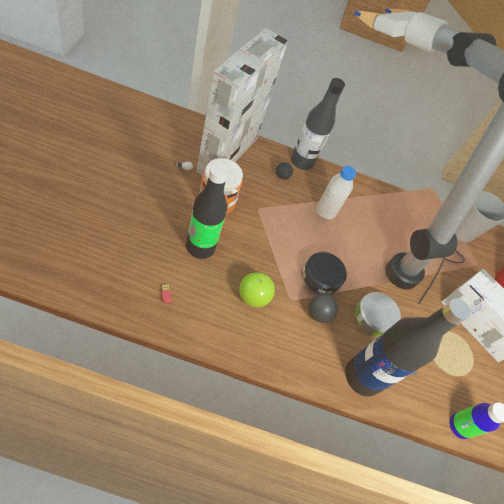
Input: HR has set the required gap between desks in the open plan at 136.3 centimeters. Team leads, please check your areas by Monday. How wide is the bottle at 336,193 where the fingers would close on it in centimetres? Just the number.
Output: 4.7
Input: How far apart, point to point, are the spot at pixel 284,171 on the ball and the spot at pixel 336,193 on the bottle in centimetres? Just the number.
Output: 14.1
